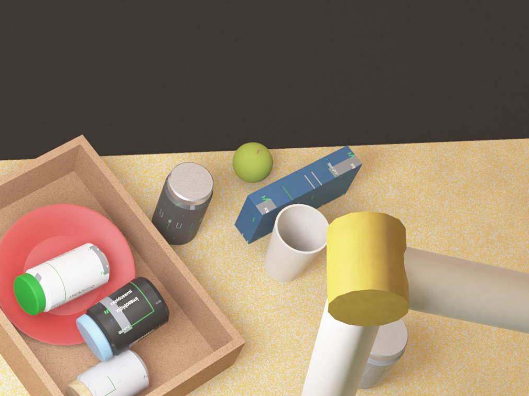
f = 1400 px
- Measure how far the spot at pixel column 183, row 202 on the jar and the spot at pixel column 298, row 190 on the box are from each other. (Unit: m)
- 0.18 meters
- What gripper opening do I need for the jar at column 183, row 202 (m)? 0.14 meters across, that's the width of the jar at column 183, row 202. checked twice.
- 0.14 meters
